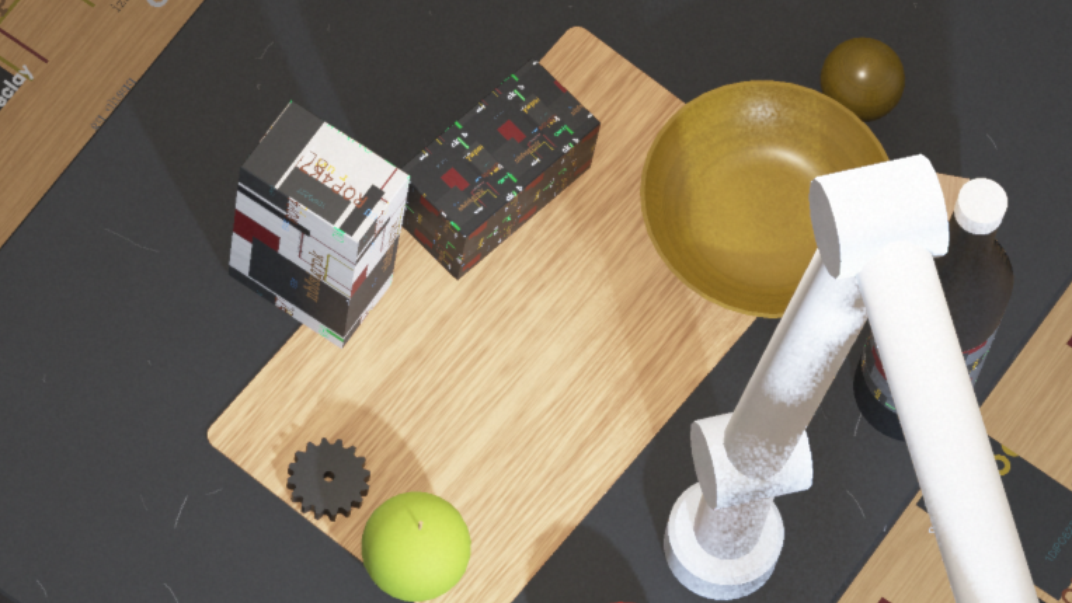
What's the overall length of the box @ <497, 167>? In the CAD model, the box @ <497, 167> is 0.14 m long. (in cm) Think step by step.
True size ≈ 14.0 cm (given)
Answer: 14.0 cm
